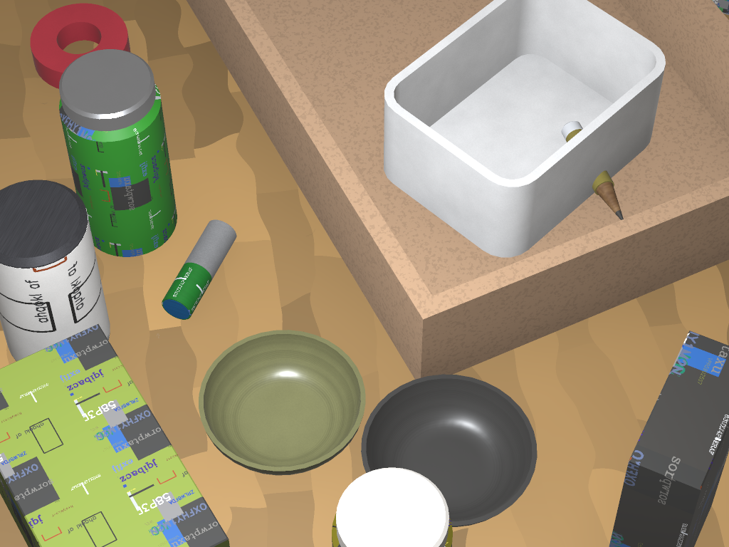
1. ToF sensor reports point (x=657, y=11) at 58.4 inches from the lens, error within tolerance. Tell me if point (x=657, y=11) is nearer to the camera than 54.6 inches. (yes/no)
No
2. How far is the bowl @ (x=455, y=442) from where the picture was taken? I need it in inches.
50.2 inches
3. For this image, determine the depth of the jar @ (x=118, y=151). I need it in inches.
50.1 inches
